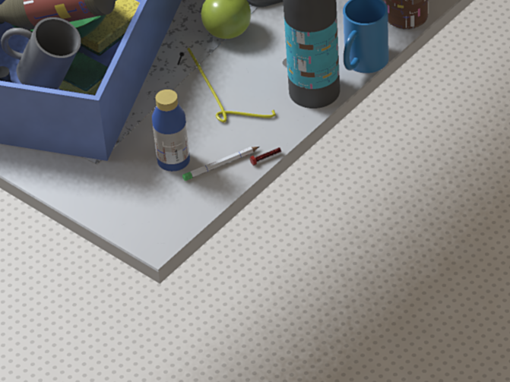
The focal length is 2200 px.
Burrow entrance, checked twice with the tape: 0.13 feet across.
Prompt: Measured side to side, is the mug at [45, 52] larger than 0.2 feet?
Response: yes

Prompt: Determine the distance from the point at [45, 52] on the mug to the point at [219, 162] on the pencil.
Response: ~1 foot

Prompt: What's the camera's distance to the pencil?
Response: ~10.3 feet

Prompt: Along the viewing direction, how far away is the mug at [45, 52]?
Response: ~10.2 feet

